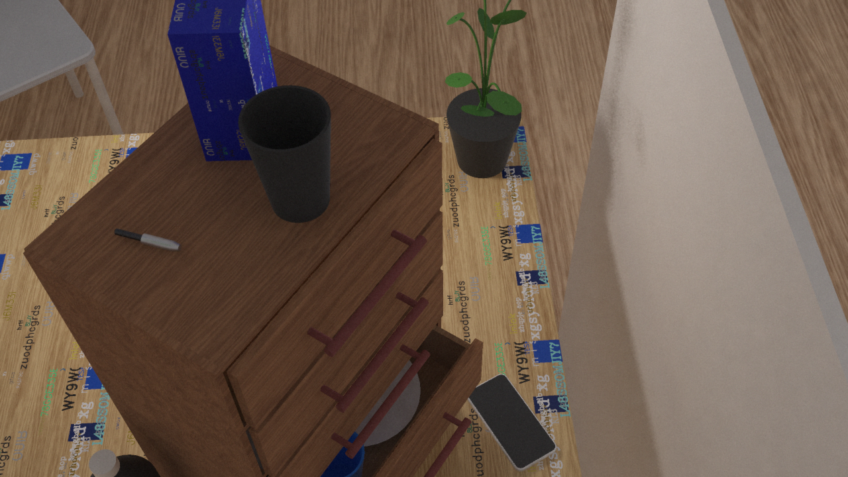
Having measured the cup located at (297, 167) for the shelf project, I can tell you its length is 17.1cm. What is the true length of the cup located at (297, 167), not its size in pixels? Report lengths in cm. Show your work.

True size ≈ 17.1 cm (given)
Answer: 17.1 cm
